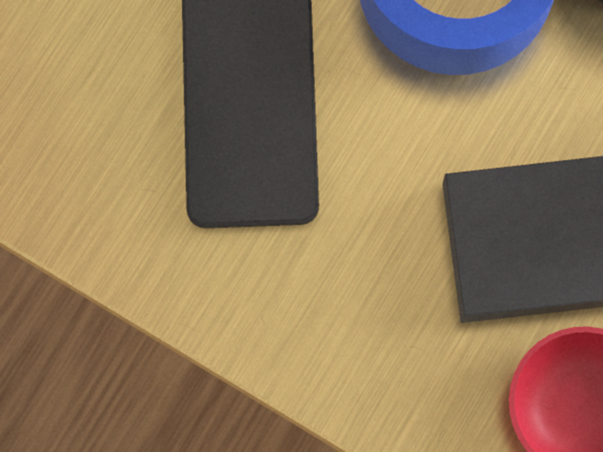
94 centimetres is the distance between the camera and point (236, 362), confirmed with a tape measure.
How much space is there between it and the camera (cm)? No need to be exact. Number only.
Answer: 94
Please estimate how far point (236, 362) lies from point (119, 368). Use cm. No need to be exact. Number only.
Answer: 66
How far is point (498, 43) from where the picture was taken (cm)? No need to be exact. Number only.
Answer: 92
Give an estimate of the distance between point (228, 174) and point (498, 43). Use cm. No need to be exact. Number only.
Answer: 16
